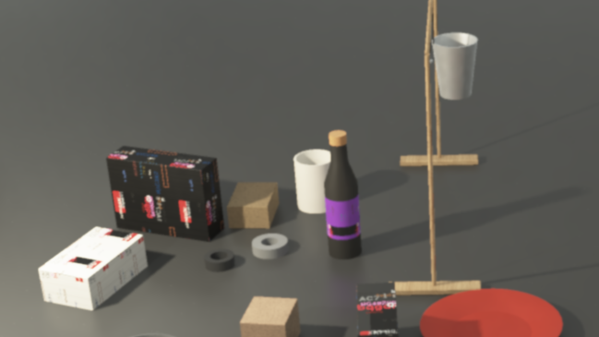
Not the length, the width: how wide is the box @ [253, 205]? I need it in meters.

0.1 m

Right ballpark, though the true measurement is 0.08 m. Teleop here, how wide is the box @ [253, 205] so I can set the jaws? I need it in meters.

0.08 m

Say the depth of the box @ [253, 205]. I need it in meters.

2.1 m

